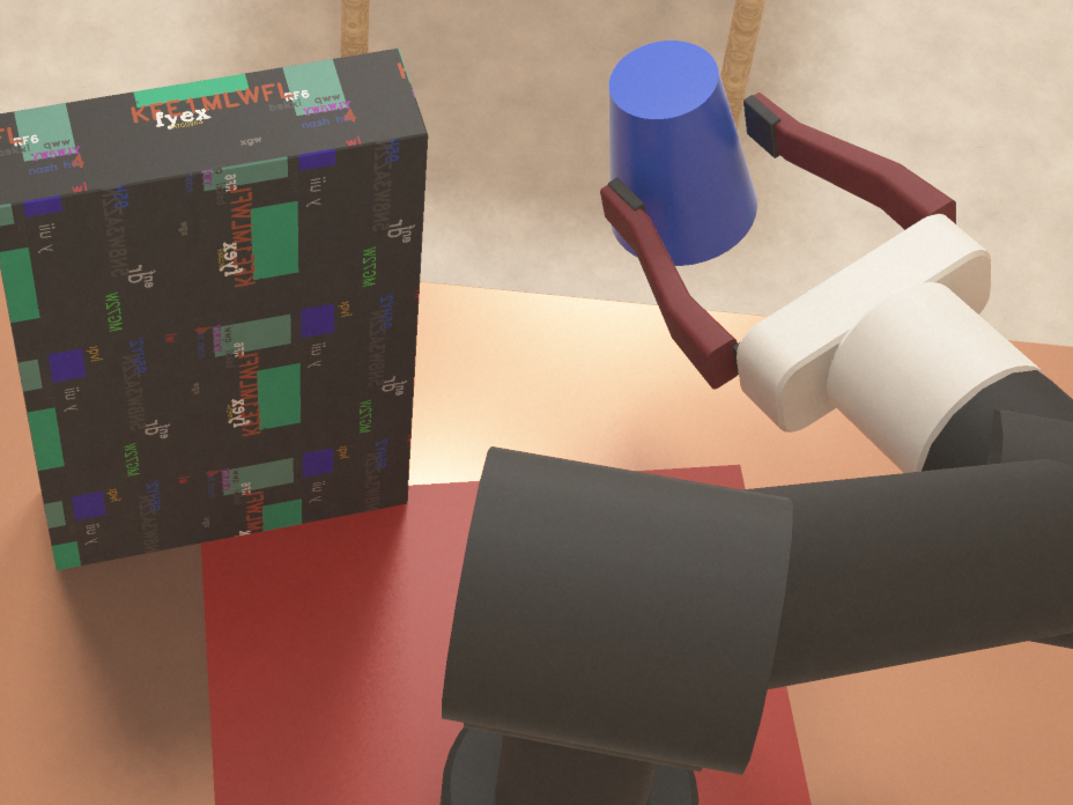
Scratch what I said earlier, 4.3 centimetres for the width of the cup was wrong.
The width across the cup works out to 6.5 centimetres.
